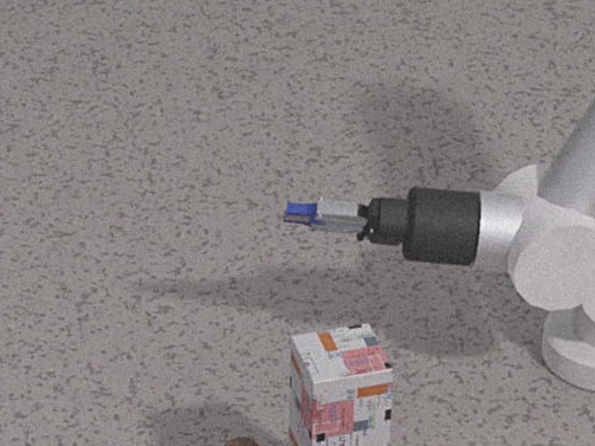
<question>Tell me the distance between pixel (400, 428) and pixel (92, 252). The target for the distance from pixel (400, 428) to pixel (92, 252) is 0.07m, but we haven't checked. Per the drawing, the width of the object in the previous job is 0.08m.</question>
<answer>Around 0.41m</answer>
